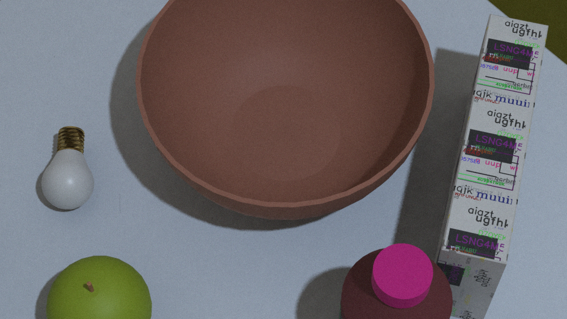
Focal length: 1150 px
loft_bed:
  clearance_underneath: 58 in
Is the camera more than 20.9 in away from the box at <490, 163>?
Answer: Yes.
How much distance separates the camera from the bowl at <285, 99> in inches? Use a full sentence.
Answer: The distance from the camera to the bowl at <285, 99> is 29.9 in.
